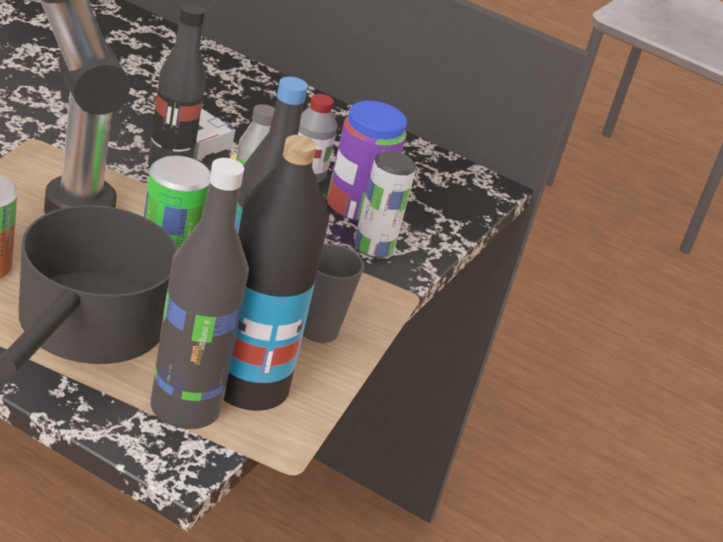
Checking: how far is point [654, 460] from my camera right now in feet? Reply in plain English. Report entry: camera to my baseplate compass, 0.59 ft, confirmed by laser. Seen from the camera, point [654, 460] lies at a depth of 8.7 ft.
